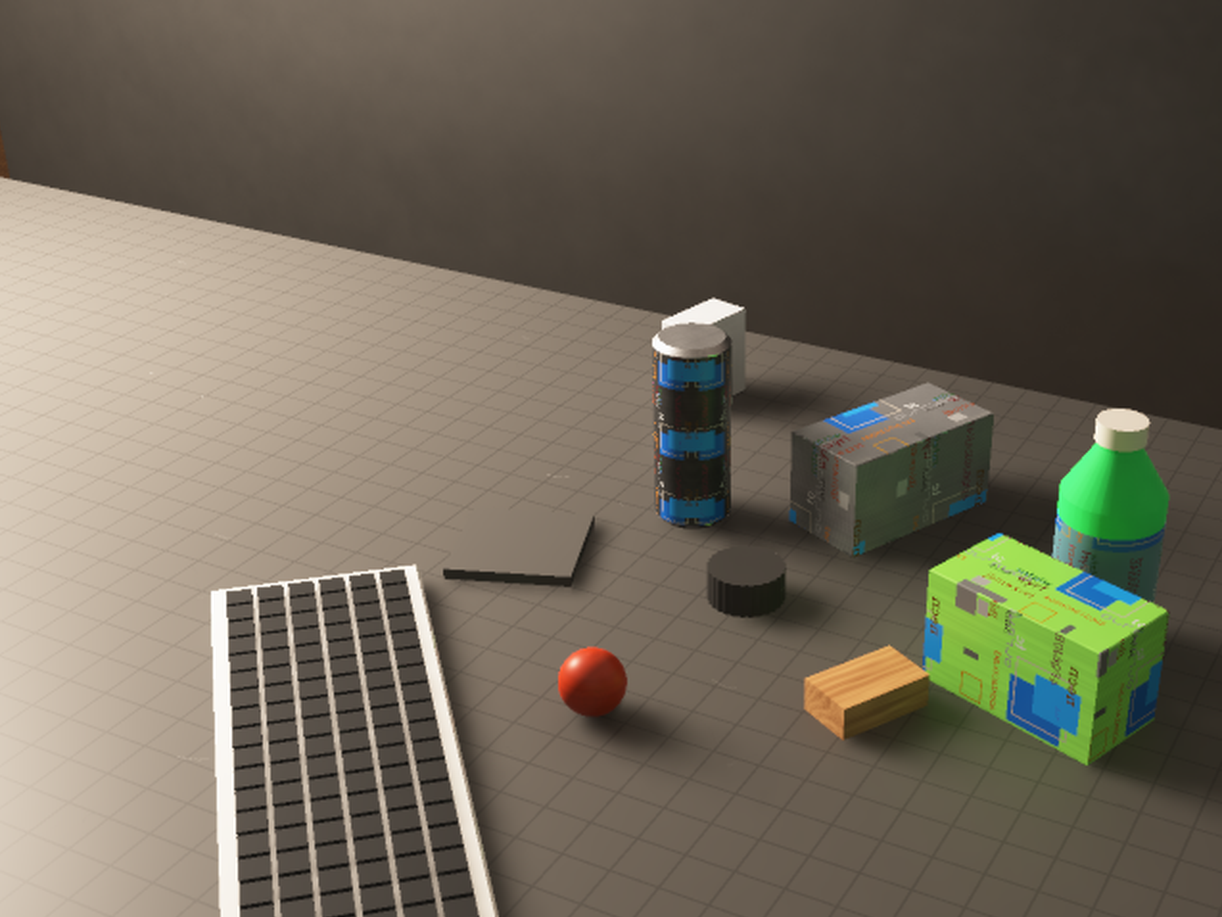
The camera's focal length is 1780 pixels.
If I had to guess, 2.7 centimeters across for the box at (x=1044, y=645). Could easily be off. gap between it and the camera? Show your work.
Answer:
Actual size ≈ 9.6 cm
Edges: (1006, 720), (1076, 568)
Size in pixels = √((1076 - 1006)² + (720 - 568)²) = 167 px
Depth = focal length · actual size / size in pixels = 1780 · 9.6 / 167 = 102.3 cm
